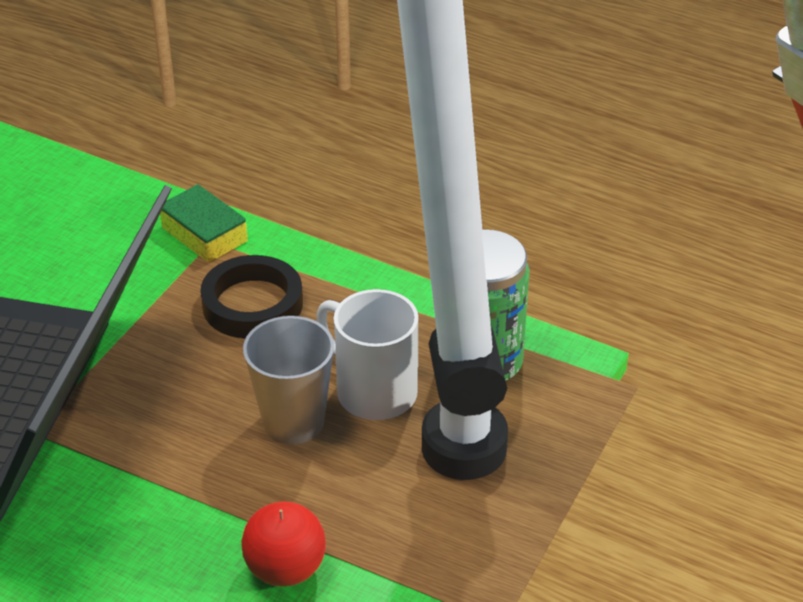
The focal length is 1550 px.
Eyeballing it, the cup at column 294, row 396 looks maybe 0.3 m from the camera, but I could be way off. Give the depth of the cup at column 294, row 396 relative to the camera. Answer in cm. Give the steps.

Physical size ≈ 12.1 cm
Opposite edges: (288, 316), (288, 443)
Apparent size = 443 - 316 = 127 px
Distance = focal length × physical size / apparent size = 1550 × 12.1 / 127 = 147.7 cm
